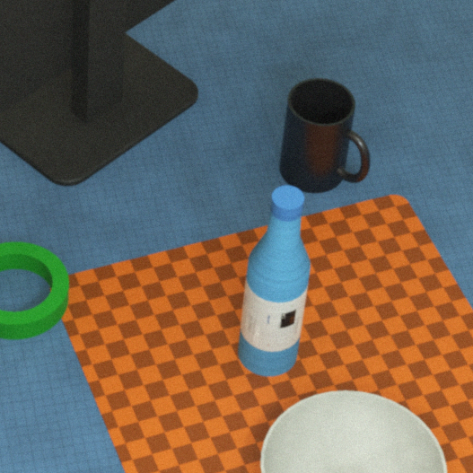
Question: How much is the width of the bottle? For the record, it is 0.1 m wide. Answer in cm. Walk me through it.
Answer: Actual size ≈ 10.0 cm (given)
So the width is 10.0 cm.
